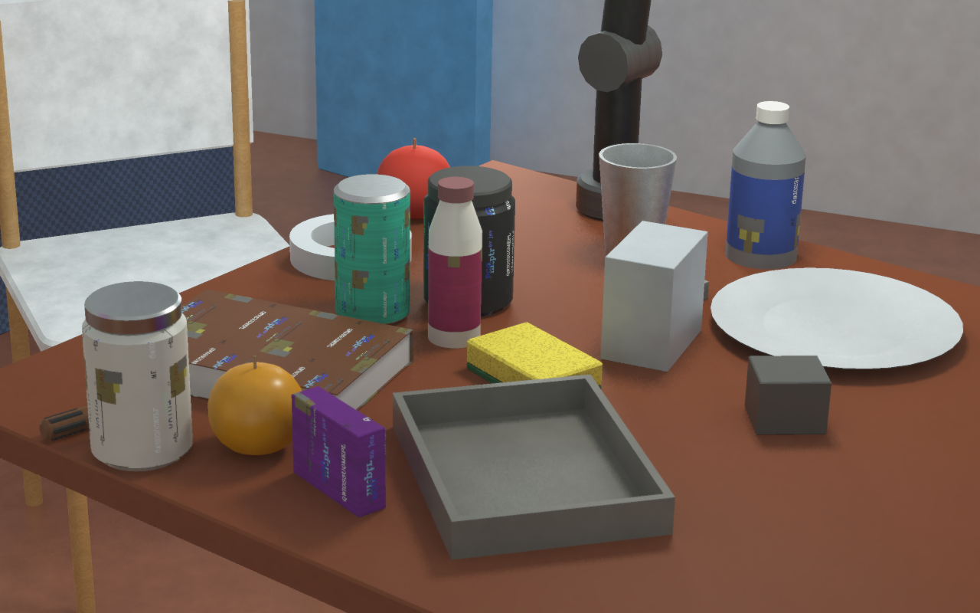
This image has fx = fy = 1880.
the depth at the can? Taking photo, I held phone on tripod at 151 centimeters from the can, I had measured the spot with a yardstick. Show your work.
Depth = 151.0 cm (your figure)
So the depth is 151.0 cm.
